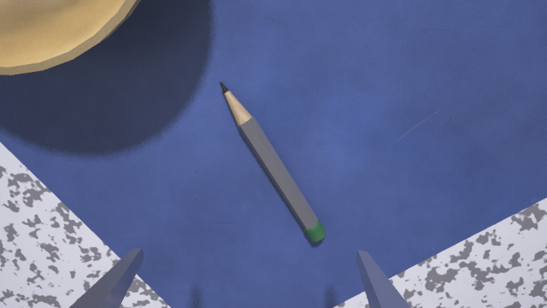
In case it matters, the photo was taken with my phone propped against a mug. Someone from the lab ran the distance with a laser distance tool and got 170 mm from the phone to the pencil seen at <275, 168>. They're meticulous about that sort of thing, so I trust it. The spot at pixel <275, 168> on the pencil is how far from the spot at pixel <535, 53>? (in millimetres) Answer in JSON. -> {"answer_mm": 141}
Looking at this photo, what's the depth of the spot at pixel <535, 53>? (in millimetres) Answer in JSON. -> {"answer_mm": 156}
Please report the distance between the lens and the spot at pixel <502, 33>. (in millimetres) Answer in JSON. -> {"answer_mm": 154}
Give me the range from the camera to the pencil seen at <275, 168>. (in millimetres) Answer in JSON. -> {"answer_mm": 170}
